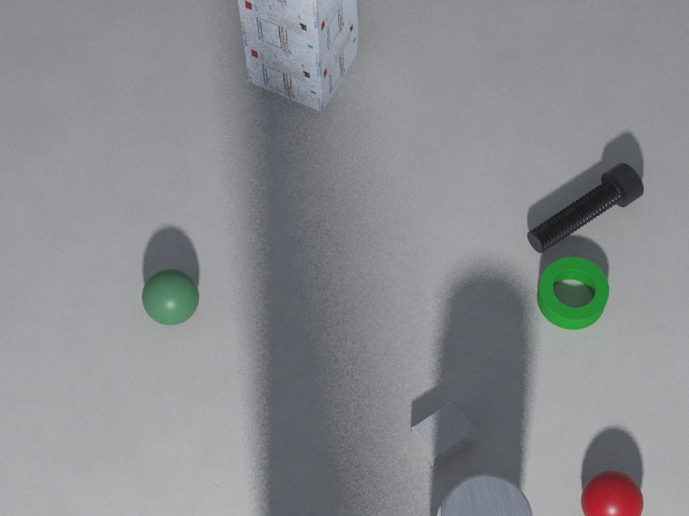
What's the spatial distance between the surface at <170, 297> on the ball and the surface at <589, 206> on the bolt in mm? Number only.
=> 326
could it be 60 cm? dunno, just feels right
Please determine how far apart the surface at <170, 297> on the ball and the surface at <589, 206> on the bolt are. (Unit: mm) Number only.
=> 326
